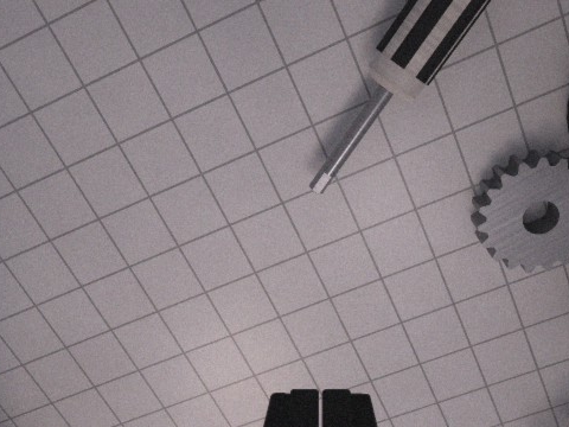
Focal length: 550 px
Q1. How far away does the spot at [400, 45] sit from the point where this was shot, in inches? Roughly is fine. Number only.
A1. 8

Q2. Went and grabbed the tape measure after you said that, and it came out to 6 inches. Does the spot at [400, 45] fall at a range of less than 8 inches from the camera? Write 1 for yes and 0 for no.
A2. 1

